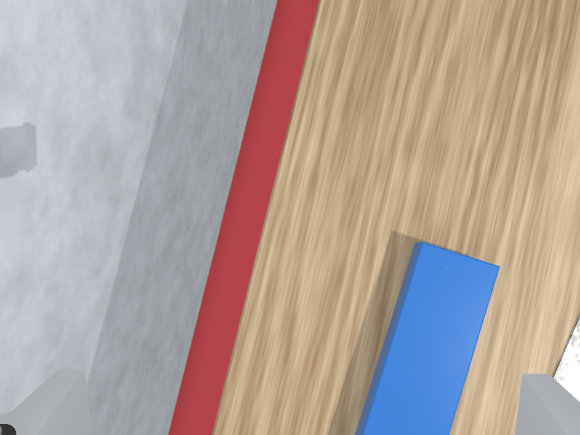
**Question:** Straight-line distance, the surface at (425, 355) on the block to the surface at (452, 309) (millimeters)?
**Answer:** 36 mm

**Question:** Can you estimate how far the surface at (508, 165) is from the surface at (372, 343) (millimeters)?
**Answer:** I'd say 168 mm.

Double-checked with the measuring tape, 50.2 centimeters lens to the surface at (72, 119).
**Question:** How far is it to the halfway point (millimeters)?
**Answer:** It works out to 251 mm.

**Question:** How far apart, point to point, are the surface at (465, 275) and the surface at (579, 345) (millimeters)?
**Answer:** Straight line: 104 mm.

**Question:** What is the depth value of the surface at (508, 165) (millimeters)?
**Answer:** 402 mm.

